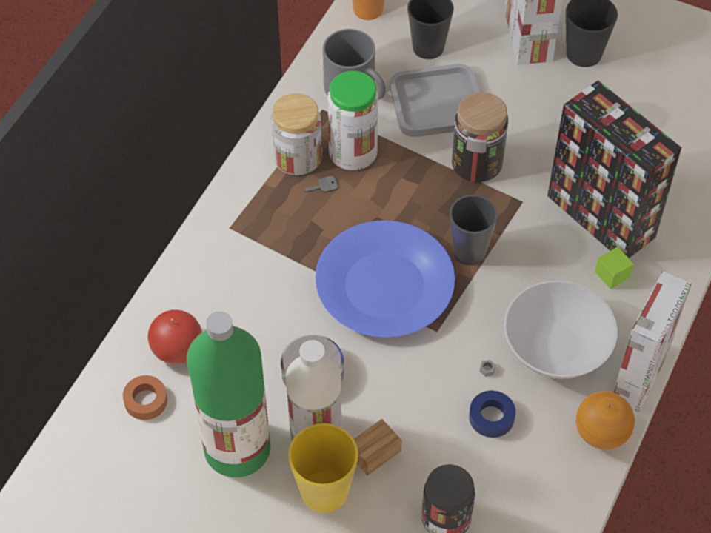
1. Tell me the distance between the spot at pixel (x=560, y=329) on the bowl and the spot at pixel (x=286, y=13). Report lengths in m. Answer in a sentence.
From the spot at pixel (x=560, y=329) on the bowl to the spot at pixel (x=286, y=13) it is 1.79 m.
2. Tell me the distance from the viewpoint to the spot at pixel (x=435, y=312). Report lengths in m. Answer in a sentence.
Along the camera's viewing axis, the spot at pixel (x=435, y=312) is 2.07 m out.
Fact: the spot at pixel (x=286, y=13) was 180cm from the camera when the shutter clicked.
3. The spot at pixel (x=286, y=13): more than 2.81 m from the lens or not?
No.
